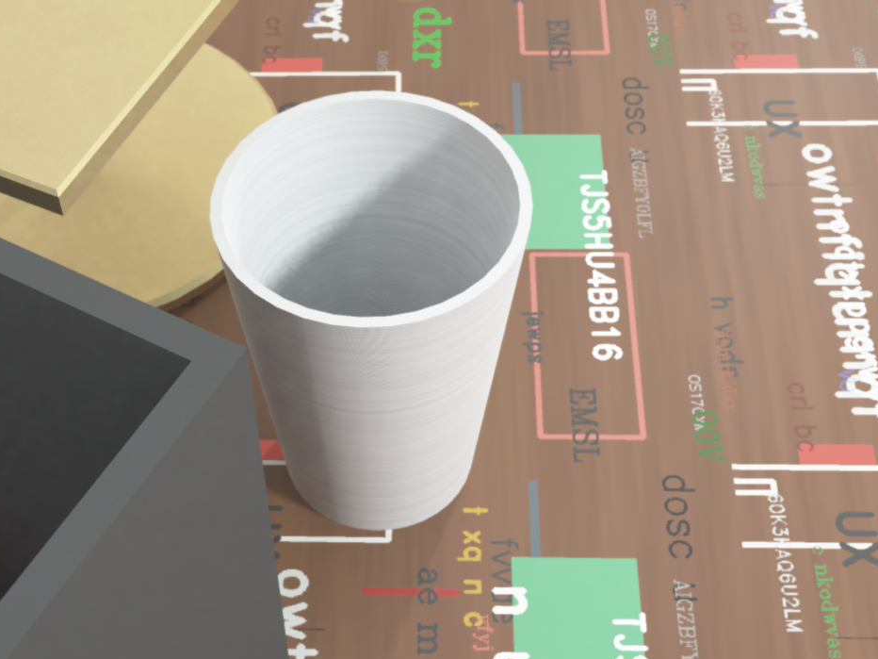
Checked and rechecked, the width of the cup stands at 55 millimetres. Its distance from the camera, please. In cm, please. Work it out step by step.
Real size = 5.5 cm (from the question)
Edge pixels: (225, 271), (502, 340)
Size in the image = √((502 − 225)² + (340 − 271)²) = 285 px
Focal length ≈ 1630 px
Depth = focal length × real size ÷ size in the image = 1630 × 5.5 ÷ 285 = 31.5 cm
